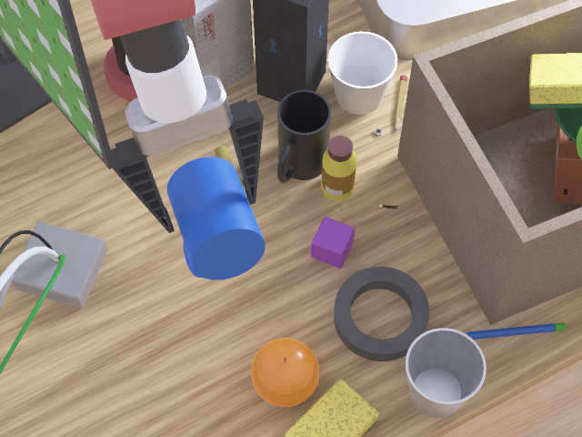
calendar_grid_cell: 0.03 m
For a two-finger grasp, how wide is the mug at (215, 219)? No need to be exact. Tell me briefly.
The physical width of the mug at (215, 219) comes out to 0.07 m.
